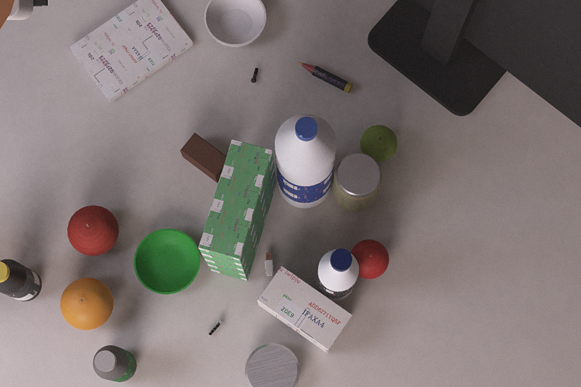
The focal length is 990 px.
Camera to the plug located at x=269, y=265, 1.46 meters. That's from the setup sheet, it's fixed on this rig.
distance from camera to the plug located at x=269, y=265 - 1.46 meters.
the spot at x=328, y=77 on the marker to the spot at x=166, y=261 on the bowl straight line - 0.37 meters.
